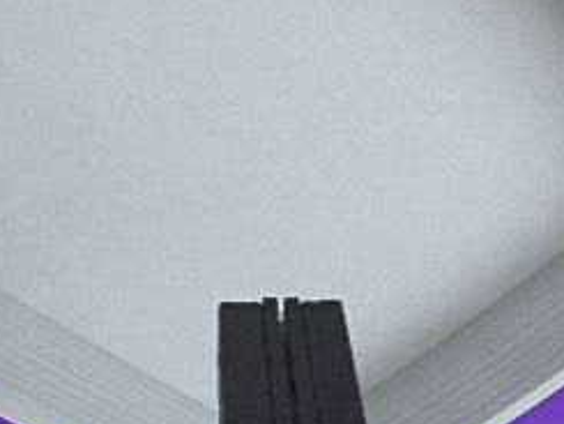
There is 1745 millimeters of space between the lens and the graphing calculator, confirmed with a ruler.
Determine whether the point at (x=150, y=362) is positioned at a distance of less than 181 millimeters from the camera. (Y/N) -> N
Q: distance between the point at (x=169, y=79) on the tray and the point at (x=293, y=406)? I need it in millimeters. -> 96
